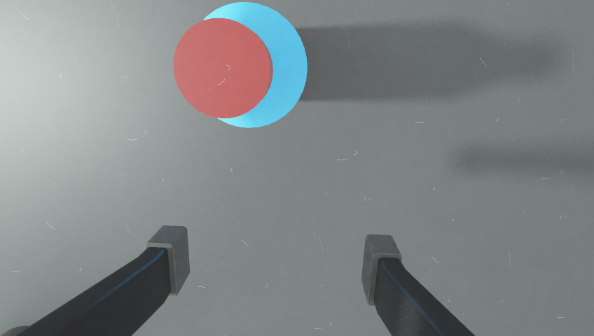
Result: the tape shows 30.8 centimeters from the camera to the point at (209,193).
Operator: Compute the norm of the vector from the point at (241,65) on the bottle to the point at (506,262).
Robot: 33.5 centimeters.
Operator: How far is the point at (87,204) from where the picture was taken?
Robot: 31.2 centimeters.
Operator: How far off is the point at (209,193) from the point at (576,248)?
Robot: 34.8 centimeters.
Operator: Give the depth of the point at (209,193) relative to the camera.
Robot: 30.8 centimeters.
